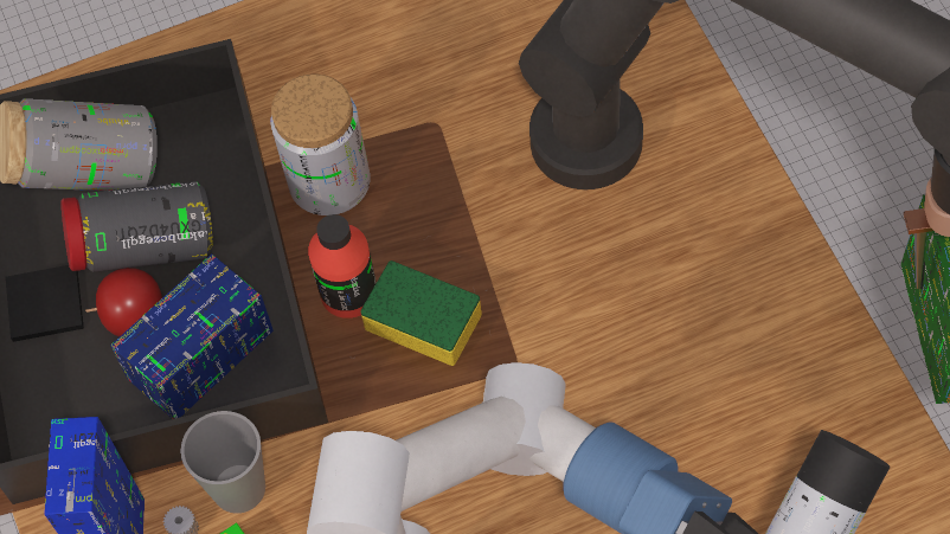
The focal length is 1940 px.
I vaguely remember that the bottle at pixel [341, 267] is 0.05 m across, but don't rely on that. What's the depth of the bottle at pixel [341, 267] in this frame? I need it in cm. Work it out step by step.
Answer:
Physical size ≈ 5.2 cm
Edges: (314, 273), (369, 259)
Size in the image = √((369 - 314)² + (273 - 259)²) = 57 px
Depth = focal length × physical size / size in the image = 1940 × 5.2 / 57 = 177.0 cm
